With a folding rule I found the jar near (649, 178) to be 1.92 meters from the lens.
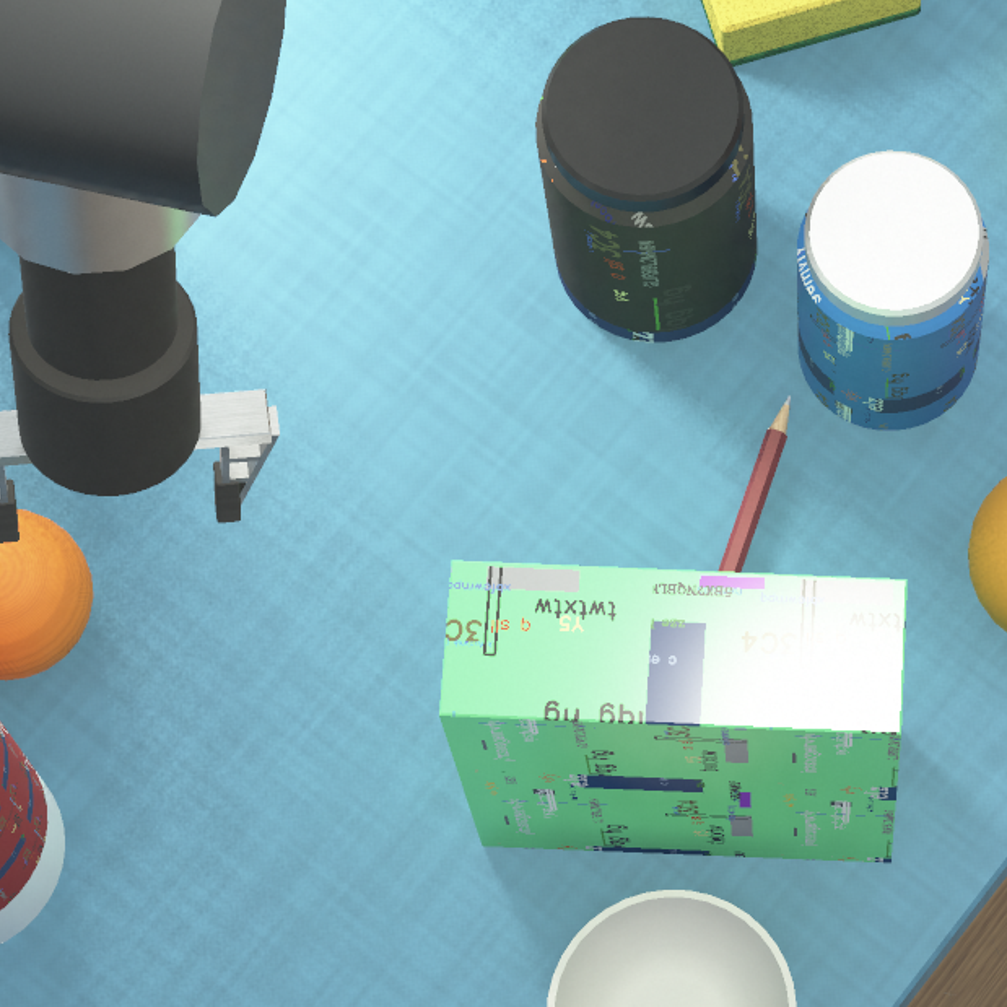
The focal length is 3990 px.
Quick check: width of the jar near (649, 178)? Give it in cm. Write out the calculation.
Distance from the camera = 192.0 cm (as stated)
Opposite edges: (544, 183), (754, 175)
Size in the image = sqrt((754 - 544)^2 + (183 - 175)^2) = 210 px
True size = distance from the camera * size in the image / focal length = 192.0 * 210 / 3990 = 10.1 cm
